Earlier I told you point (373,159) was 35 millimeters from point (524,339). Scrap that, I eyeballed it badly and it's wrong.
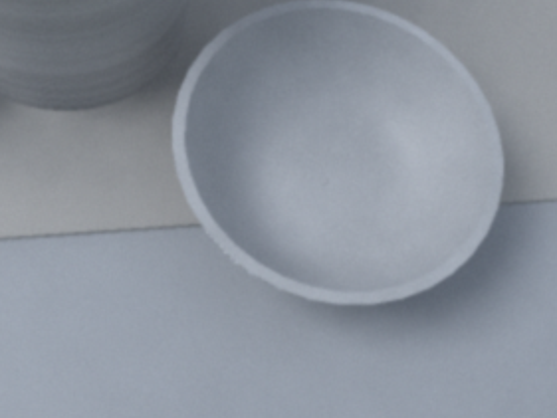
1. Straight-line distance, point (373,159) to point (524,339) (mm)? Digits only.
68
